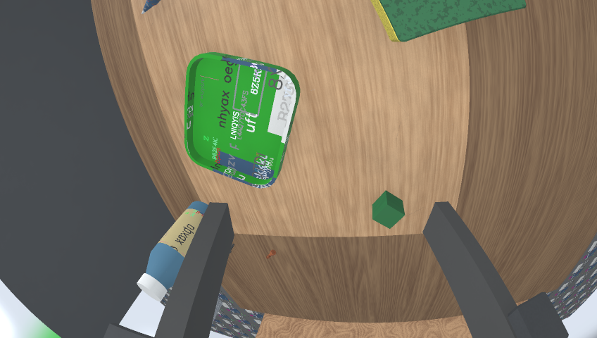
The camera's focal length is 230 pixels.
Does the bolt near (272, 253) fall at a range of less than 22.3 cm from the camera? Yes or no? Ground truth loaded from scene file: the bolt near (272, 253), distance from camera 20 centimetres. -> yes
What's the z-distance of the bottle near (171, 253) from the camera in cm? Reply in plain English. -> It's 14.6 cm away.
